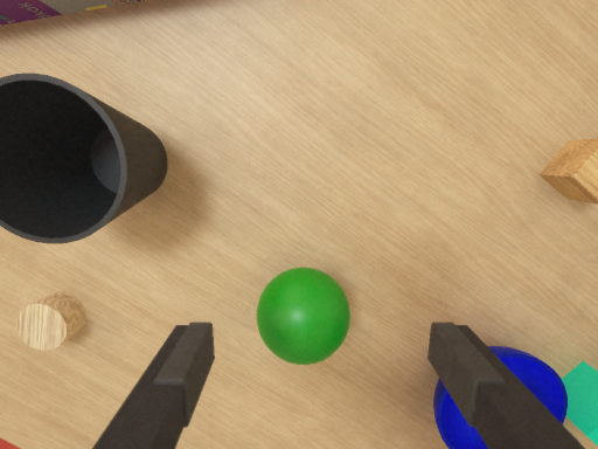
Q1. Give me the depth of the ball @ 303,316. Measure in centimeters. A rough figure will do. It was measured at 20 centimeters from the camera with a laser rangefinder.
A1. 20 centimeters

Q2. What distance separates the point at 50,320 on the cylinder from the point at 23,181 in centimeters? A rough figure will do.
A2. ~11 centimeters

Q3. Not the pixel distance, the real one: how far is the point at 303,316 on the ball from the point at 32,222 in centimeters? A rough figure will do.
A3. ~16 centimeters

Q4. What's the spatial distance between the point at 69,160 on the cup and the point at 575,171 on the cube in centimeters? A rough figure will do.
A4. ~34 centimeters

